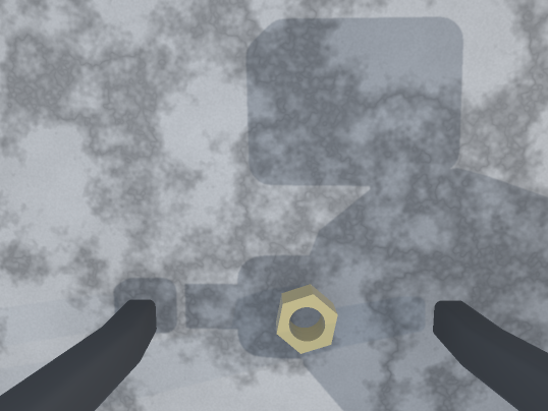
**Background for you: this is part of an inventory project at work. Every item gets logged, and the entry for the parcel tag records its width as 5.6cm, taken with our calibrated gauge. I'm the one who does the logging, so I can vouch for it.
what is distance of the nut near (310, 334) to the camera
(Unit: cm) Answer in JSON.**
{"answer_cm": 12.3}

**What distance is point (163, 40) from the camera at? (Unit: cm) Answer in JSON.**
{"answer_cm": 11.3}

